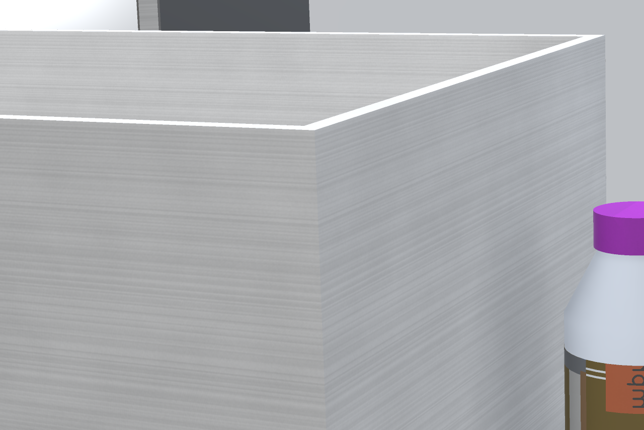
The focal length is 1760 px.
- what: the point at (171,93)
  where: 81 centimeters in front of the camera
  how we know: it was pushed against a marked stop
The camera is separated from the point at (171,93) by 81 centimeters.
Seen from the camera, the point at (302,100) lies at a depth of 78 centimeters.
